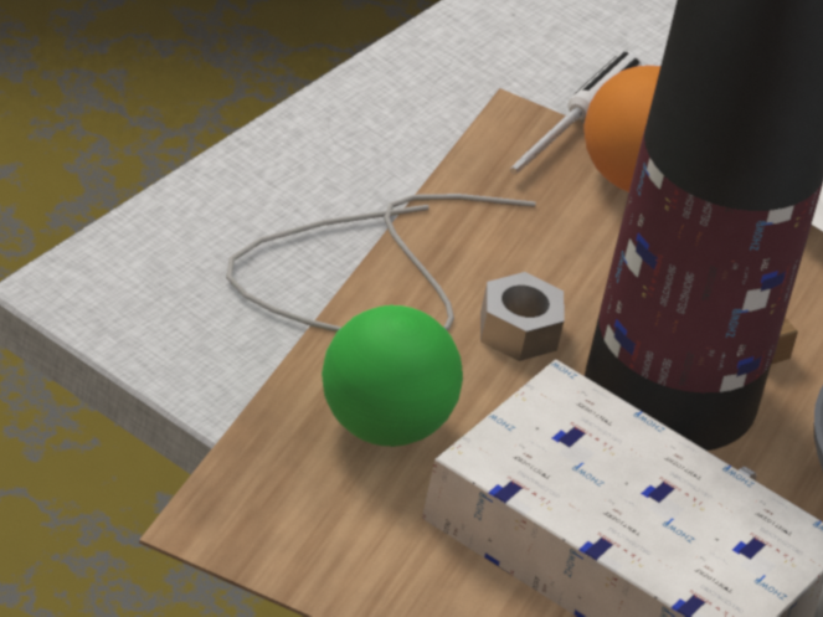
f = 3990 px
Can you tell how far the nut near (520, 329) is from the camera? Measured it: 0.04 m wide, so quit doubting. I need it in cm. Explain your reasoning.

Actual size ≈ 4.0 cm, as given
Opposite edges: (481, 316), (564, 316)
Size in the image = 564 - 481 = 83 px
Distance = focal length · actual size / size in the image = 3990 · 4.0 / 83 = 192.3 cm
